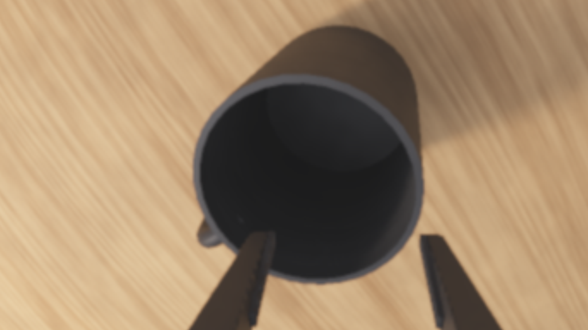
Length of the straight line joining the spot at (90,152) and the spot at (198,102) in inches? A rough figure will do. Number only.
4
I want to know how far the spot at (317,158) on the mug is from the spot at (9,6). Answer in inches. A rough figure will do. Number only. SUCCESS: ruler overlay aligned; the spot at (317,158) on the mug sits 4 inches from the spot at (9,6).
4
